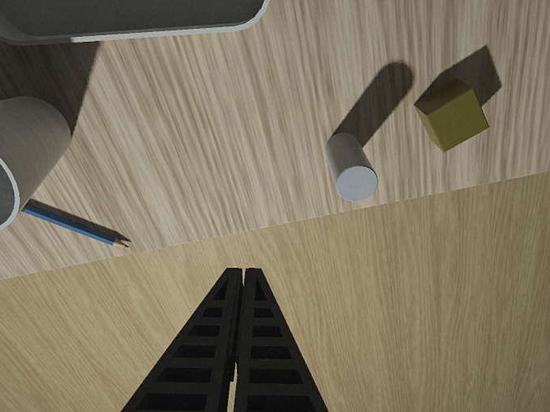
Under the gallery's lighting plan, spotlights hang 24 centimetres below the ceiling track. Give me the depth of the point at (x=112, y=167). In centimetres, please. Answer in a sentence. I'd say 33.9 centimetres.
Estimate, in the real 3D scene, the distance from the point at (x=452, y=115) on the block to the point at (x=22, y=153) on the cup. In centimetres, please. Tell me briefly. Close to 31.1 centimetres.
